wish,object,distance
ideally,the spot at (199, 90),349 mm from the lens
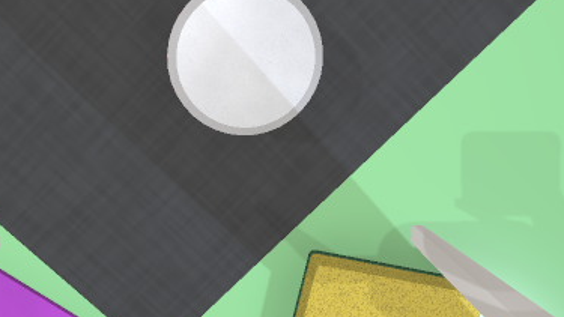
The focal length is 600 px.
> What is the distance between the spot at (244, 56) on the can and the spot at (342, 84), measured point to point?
142 mm
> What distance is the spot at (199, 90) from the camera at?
252 mm
